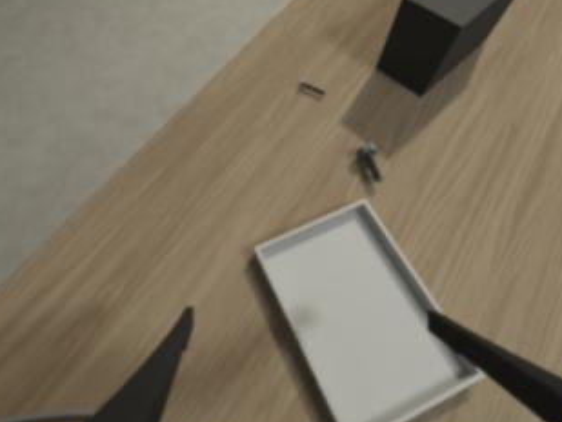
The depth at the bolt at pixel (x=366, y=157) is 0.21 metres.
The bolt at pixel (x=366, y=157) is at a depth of 0.21 metres.
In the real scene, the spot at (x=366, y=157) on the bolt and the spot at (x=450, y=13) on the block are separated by 0.09 metres, point to point.
